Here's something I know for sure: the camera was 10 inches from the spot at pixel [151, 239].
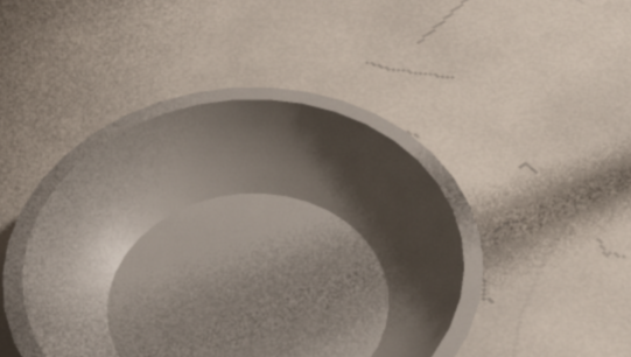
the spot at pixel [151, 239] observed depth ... 10 inches
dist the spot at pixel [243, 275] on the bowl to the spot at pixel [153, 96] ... 2 inches
